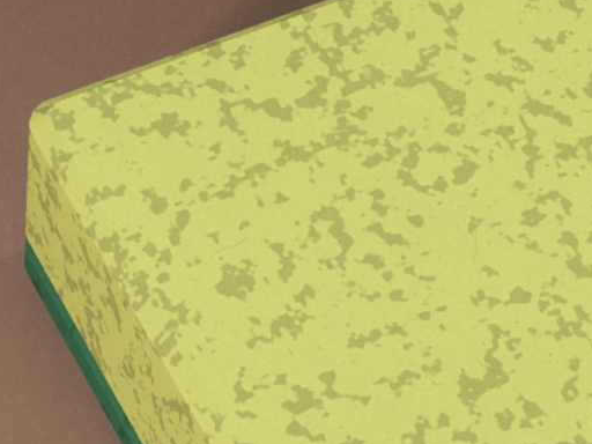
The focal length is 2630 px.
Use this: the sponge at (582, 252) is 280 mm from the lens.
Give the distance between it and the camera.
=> 280 mm
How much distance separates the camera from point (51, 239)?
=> 292 mm
